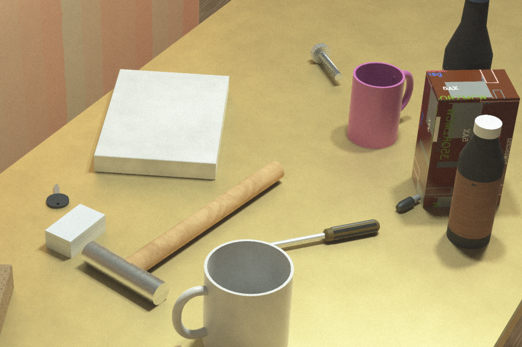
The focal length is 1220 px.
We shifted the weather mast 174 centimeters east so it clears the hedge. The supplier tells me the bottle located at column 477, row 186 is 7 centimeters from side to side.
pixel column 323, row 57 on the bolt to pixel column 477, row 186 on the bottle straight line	62 centimeters
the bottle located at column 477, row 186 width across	7 centimeters
